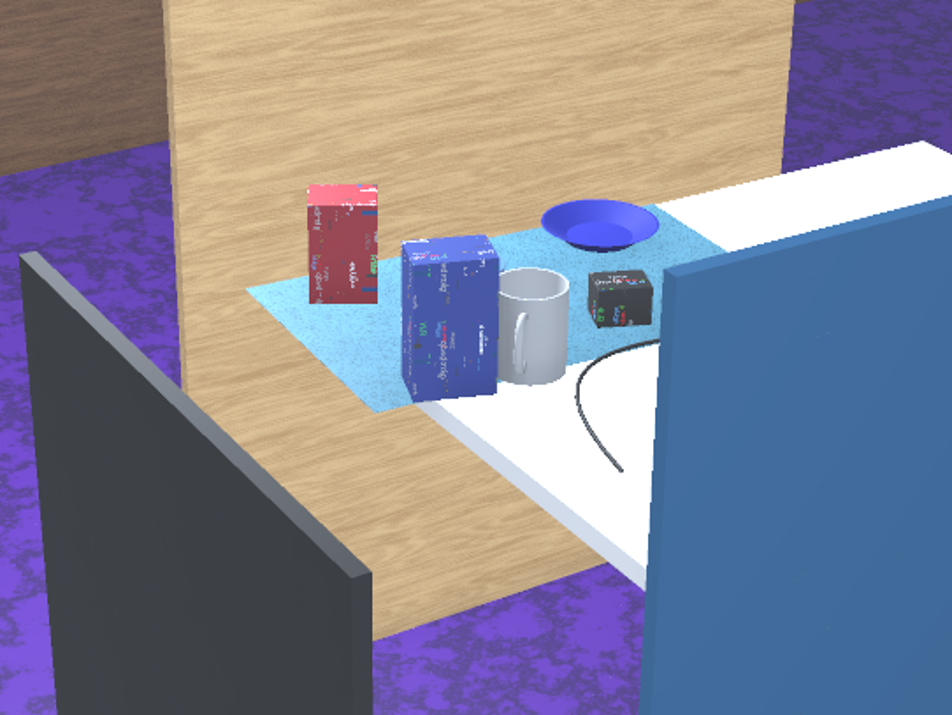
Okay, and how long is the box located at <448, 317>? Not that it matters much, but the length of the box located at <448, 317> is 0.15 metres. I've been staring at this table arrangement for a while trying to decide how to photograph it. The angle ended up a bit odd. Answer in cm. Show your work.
True size = 15.0 cm, as given
There's nothing to calculate: the length is 15.0 cm.
